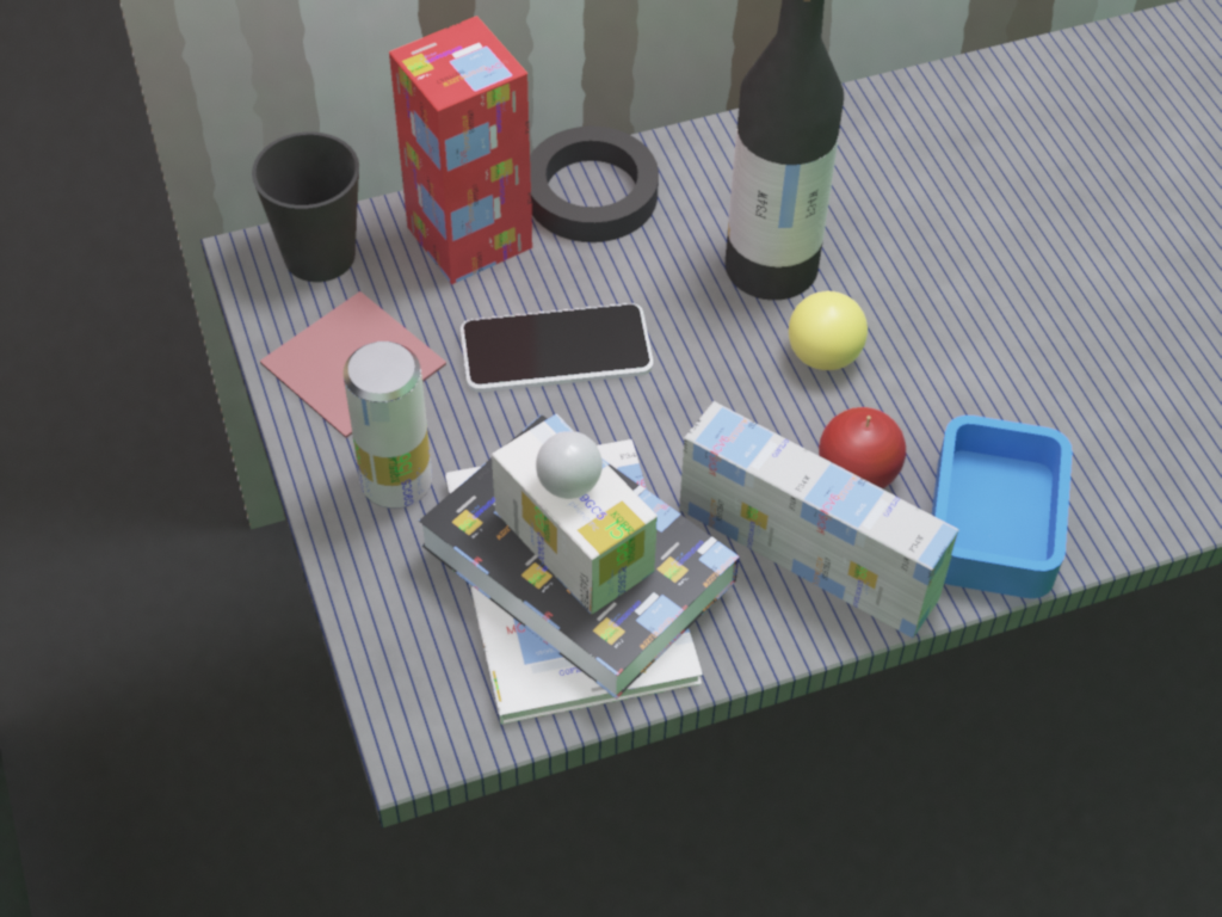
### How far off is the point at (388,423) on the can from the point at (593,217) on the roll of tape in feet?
1 foot

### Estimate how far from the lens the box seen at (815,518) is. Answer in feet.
4.3 feet

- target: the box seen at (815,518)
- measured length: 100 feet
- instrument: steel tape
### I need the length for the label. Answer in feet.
It looks closer to 0.7 feet, so I'd double-check that 100 feet.

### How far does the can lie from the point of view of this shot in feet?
4.3 feet

